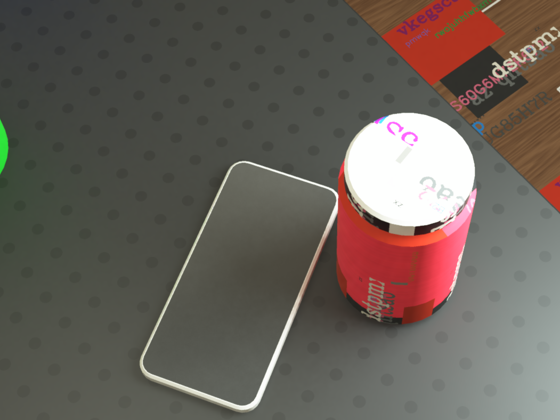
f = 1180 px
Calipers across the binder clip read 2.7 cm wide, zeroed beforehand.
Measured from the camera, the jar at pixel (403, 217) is 61 cm away.
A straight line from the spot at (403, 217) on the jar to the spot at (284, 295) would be 14.2 cm long.
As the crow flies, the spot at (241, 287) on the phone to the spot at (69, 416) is 12.8 cm.
